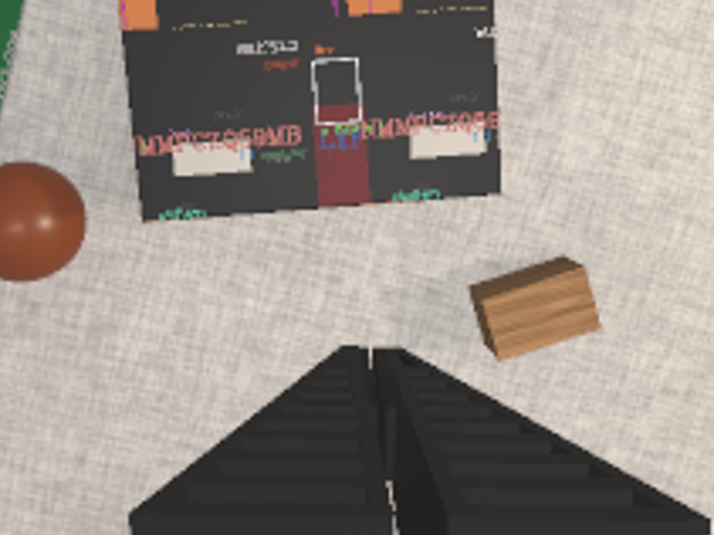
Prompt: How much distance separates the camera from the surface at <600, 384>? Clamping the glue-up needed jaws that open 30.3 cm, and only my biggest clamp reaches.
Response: 30.3 cm

